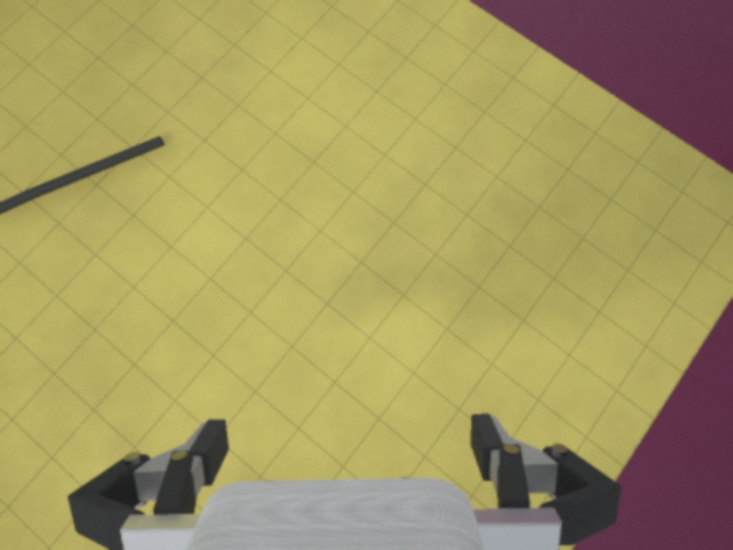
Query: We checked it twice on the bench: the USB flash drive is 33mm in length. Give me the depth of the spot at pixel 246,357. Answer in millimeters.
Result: 239mm
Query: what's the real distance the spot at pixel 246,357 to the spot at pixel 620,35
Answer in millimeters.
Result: 1542mm
